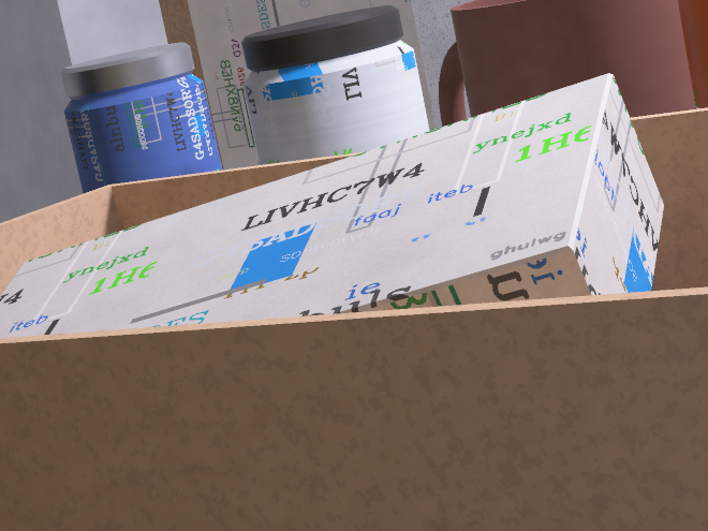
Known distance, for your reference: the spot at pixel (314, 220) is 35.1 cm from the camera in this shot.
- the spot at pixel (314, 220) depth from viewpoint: 35.1 cm
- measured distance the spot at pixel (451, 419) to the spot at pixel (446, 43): 85.2 cm
